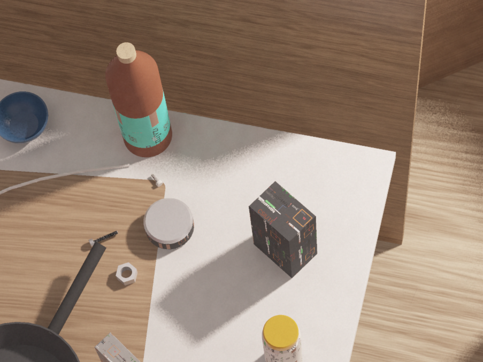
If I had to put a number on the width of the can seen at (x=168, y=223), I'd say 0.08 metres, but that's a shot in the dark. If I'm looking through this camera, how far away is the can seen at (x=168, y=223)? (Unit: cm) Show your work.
Physical size ≈ 8.3 cm
Opposite edges: (145, 229), (192, 217)
Size in pixels = √((192 − 145)² + (229 − 217)²) = 49 px
Focal length ≈ 1560 px
Distance = focal length × physical size / size in pixels = 1560 × 8.3 / 49 = 264.2 cm
